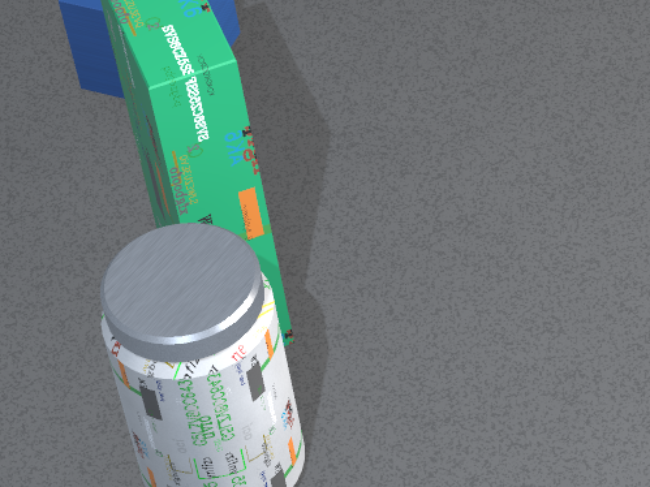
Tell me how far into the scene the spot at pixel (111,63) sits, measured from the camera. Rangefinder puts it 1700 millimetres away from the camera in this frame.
No need to estimate: it's 1700 millimetres.

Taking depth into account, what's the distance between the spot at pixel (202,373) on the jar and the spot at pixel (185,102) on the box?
It comes to 132 millimetres.

